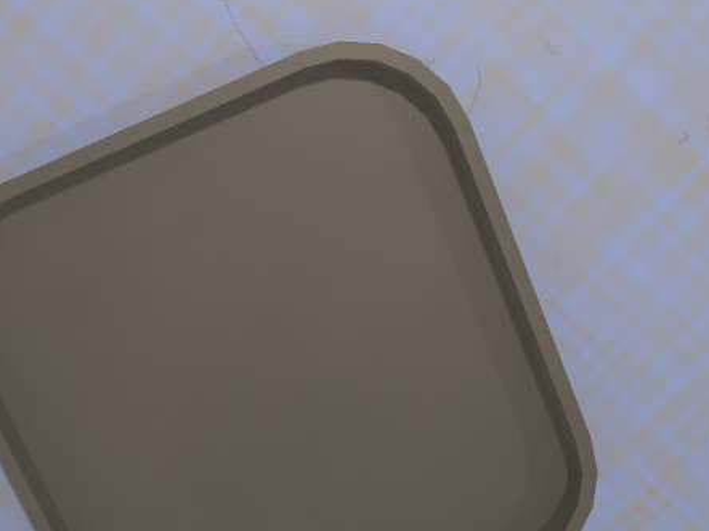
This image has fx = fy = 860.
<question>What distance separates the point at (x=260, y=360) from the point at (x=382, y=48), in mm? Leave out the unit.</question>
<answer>89</answer>
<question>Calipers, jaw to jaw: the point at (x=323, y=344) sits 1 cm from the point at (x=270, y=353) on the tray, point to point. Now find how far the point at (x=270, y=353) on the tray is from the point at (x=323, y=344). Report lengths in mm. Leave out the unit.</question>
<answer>10</answer>
